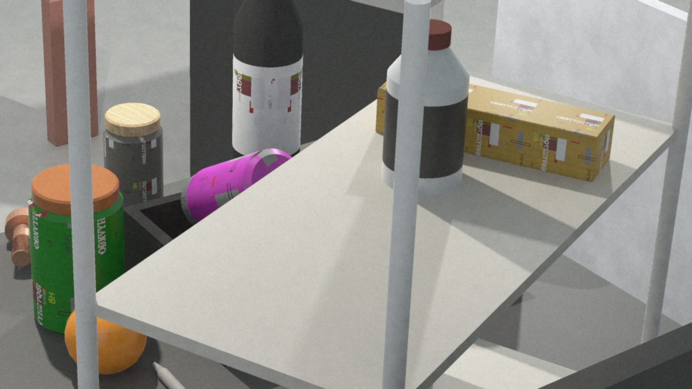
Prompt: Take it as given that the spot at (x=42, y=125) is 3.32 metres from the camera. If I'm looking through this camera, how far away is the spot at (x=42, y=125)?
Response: The camera is 3.32 metres from the spot at (x=42, y=125).

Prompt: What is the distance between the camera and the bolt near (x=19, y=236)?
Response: 1.47 metres from the camera.

